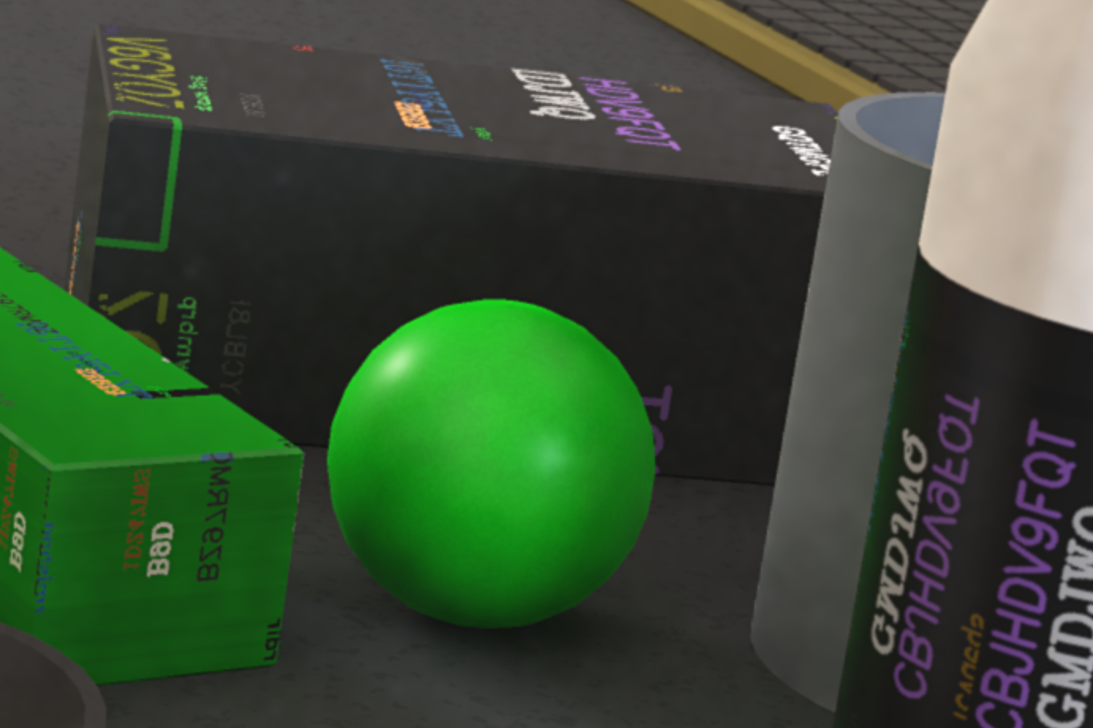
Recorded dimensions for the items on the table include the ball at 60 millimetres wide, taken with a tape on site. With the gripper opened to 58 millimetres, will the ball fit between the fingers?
nope
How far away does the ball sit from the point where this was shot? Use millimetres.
about 610 millimetres
